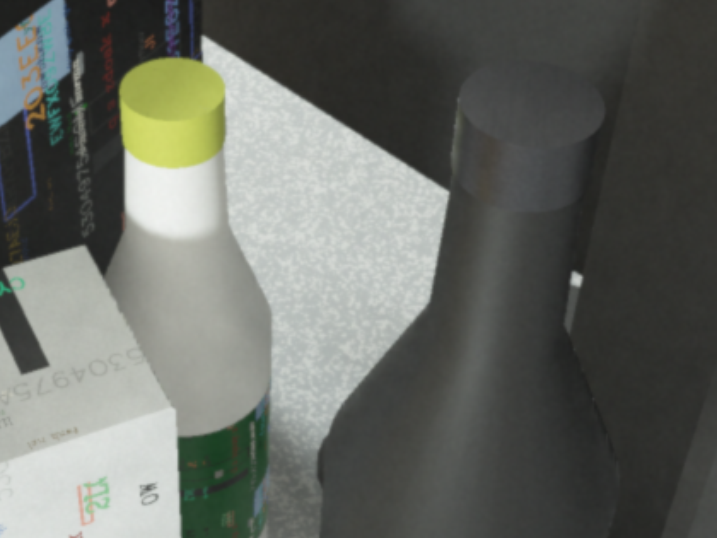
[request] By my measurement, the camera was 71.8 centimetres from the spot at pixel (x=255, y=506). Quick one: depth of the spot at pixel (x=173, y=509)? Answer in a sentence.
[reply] It's 56.4 centimetres away.
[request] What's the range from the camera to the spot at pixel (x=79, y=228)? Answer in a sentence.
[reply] The depth is 71.6 centimetres.
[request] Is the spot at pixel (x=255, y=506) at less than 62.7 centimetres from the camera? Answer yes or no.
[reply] No.
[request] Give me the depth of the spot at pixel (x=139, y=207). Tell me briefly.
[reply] 59.6 centimetres.
